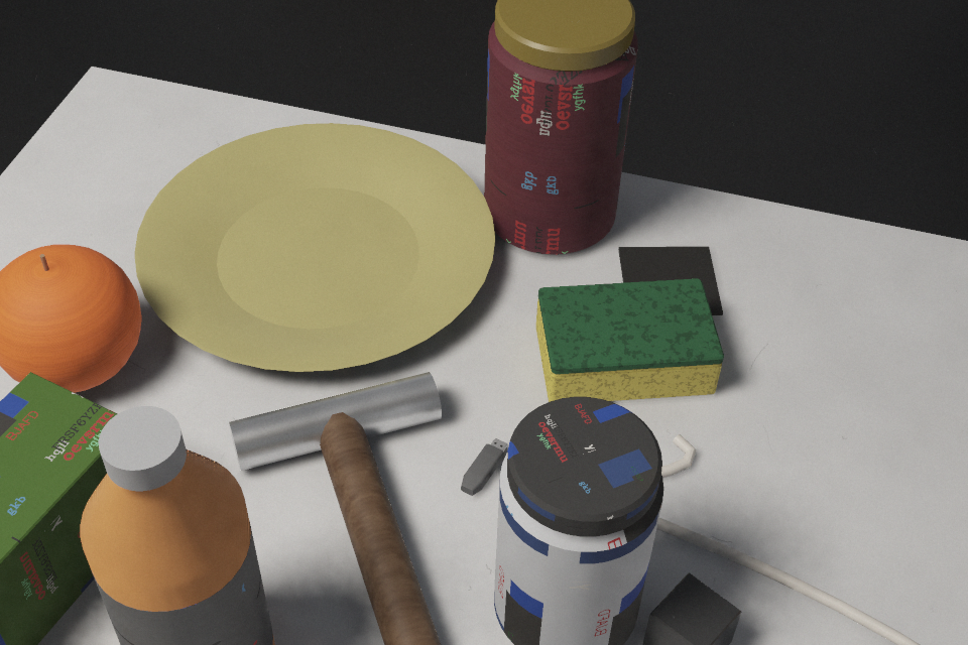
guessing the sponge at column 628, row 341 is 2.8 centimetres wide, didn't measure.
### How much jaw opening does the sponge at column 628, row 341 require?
Roughly 6.8 centimetres.

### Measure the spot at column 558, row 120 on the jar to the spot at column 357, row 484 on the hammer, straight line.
Roughly 23 centimetres.

